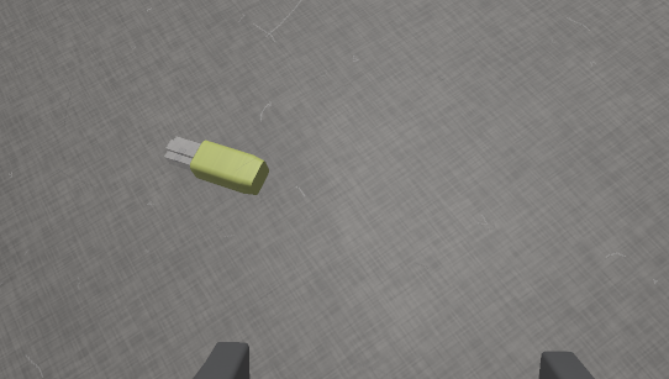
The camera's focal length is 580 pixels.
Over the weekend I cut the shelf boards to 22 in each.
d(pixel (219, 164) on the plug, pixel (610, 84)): 7 in
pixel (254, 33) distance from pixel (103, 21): 3 in
